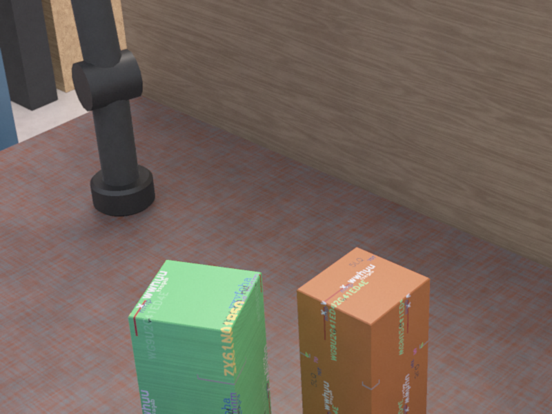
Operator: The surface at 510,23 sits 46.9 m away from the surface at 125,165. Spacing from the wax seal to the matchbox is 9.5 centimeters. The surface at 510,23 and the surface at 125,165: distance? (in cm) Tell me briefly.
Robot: About 46.9 centimeters, going by the photo. Is 46.9 m a typo?
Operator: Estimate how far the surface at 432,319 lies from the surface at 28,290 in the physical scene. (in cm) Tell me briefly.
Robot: 42.9 centimeters
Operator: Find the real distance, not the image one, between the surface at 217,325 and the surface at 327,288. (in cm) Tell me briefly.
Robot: I'd say 9.7 centimeters.
